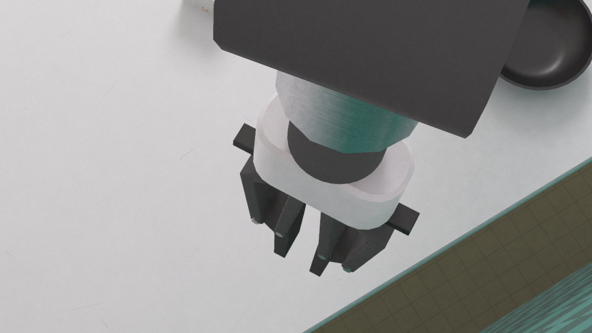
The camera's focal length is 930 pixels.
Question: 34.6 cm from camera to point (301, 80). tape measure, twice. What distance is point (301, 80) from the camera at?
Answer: 34.6 cm

